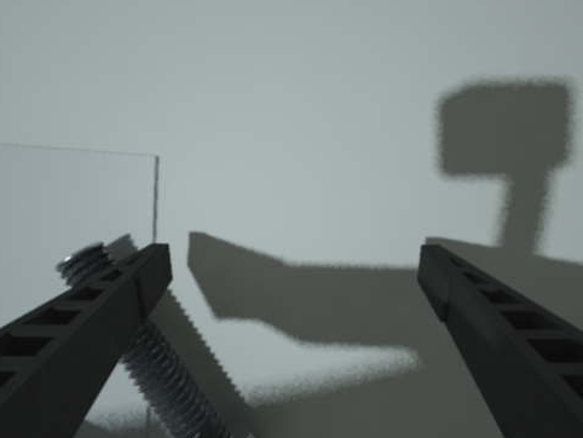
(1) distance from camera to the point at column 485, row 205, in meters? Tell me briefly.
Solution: Around 0.153 meters.
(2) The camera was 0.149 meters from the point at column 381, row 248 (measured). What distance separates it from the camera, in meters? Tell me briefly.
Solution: The depth is 0.149 meters.
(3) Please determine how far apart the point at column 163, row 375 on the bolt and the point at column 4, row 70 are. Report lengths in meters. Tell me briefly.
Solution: I get 0.131 meters.
